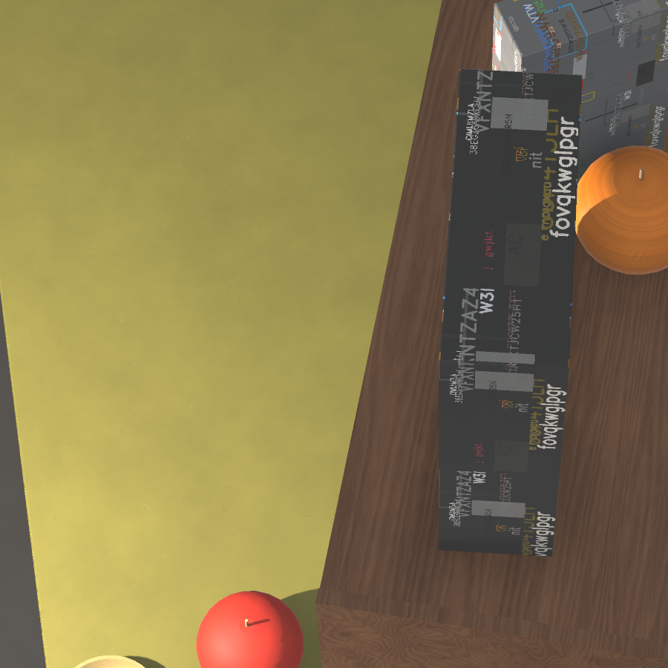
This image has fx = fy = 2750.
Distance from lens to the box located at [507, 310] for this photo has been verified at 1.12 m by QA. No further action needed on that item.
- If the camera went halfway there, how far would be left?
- 0.56 m
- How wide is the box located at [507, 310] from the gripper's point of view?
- 0.05 m
